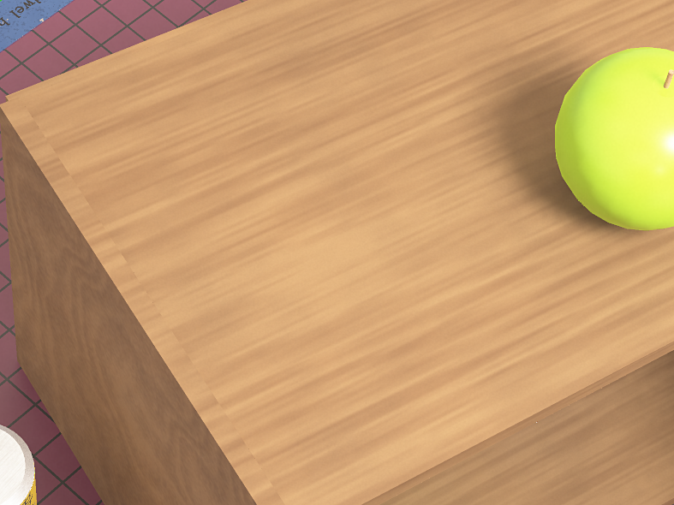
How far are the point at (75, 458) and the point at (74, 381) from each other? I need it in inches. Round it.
3

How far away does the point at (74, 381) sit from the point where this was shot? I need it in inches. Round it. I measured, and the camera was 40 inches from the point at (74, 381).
40

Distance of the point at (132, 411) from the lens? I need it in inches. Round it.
37

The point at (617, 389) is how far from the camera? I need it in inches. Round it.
45

